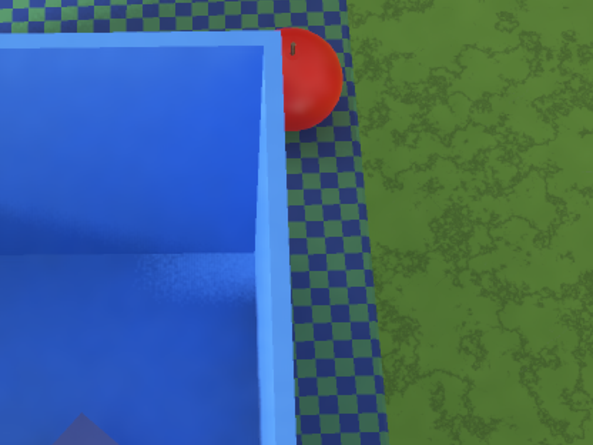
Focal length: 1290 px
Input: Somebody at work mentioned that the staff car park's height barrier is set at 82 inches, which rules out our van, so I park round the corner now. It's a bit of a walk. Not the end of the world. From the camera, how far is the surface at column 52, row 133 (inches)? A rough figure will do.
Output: 24 inches.
